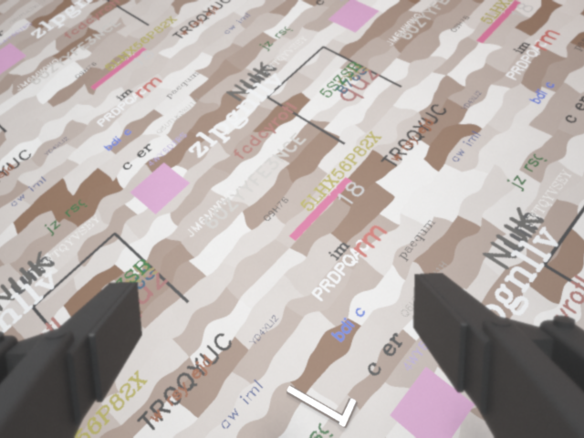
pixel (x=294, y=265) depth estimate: 36 cm
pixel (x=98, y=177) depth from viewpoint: 41 cm
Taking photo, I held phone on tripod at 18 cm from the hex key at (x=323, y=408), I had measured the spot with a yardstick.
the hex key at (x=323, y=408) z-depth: 18 cm
